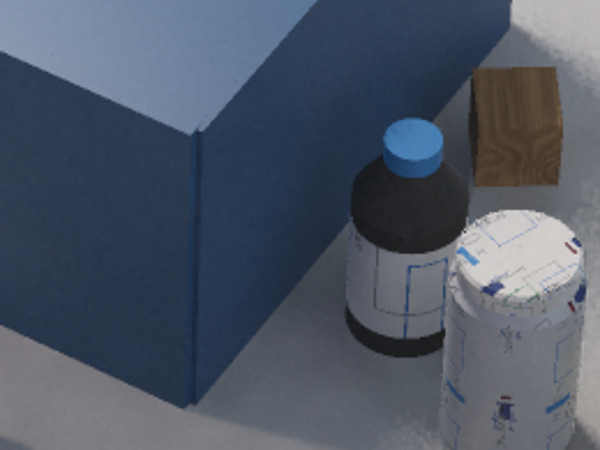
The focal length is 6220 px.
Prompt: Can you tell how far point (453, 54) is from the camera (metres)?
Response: roughly 3.4 metres

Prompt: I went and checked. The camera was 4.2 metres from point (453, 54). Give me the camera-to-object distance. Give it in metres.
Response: 4.2 metres

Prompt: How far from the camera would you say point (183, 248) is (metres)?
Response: roughly 3.9 metres

